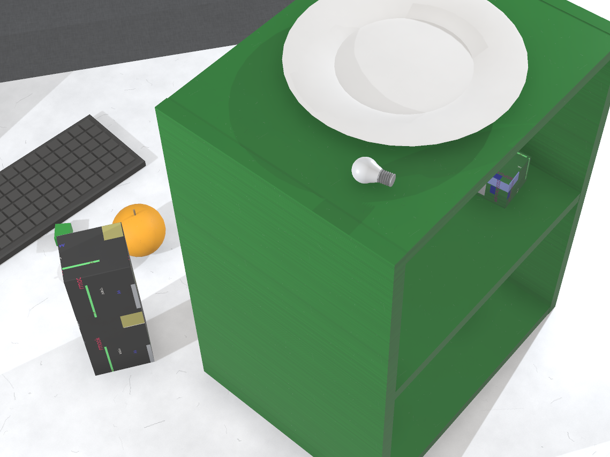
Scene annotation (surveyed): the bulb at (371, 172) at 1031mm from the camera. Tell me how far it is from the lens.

1031mm

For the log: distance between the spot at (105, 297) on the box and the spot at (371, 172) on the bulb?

approx. 501mm

